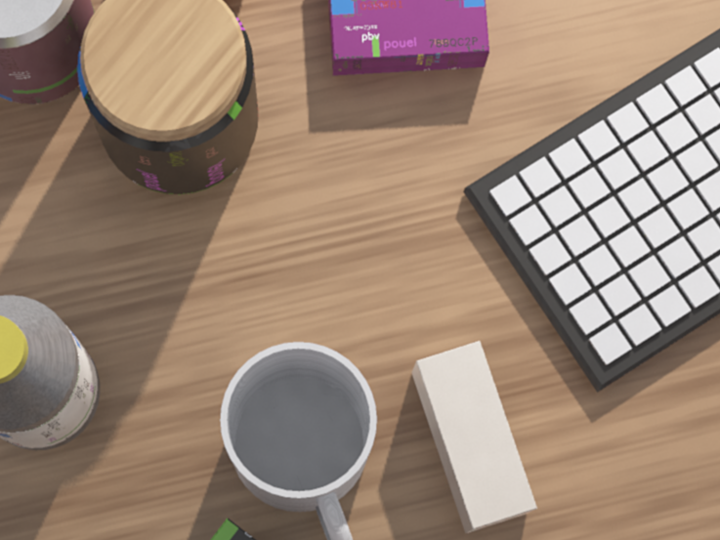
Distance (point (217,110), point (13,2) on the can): 0.117 m
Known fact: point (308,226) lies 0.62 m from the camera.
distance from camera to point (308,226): 0.62 m
